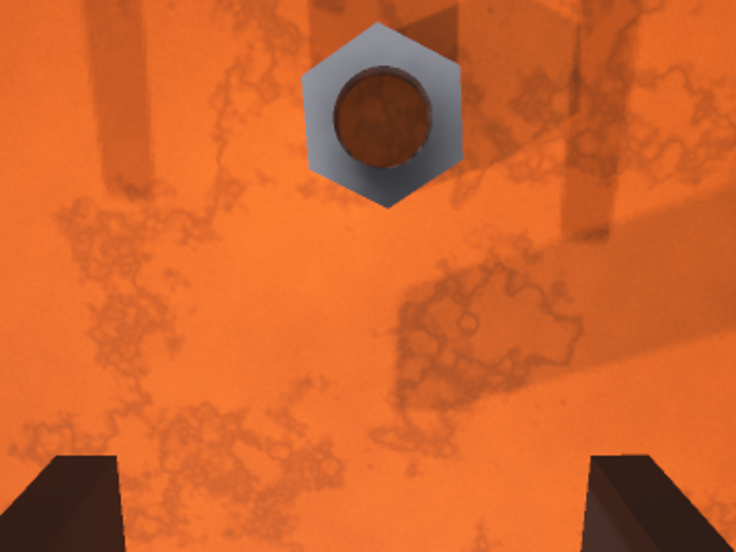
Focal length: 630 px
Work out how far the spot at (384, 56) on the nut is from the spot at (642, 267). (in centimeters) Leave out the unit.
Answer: 6.3
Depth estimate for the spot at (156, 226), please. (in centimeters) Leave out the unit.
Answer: 12.1
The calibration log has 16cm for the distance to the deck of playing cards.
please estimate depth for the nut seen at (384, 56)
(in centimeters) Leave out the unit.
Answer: 10.1
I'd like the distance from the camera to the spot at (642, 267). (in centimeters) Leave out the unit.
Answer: 12
